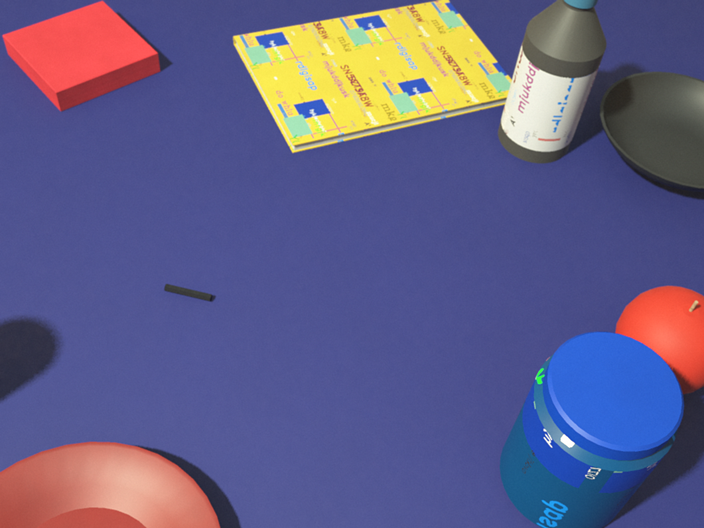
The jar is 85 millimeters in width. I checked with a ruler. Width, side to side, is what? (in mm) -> 85
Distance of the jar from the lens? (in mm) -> 469
